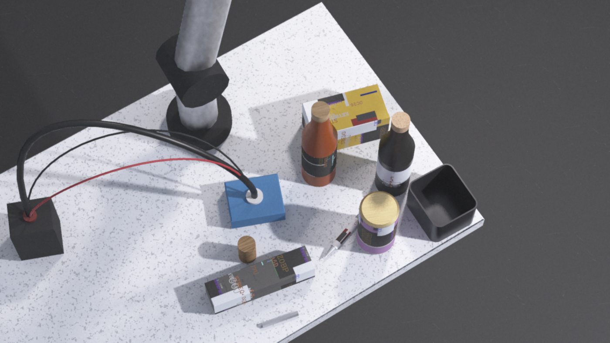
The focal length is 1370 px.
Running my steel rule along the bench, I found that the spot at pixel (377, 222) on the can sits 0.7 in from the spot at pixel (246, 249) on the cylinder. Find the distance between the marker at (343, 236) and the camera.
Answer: 7.6 feet
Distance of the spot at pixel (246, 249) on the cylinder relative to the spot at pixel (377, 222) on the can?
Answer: Roughly 0.7 feet. The 0.7 in figure must have the wrong number or unit.
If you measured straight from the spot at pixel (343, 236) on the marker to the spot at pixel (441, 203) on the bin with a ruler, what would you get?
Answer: 0.6 feet
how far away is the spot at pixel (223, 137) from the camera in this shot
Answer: 7.9 feet
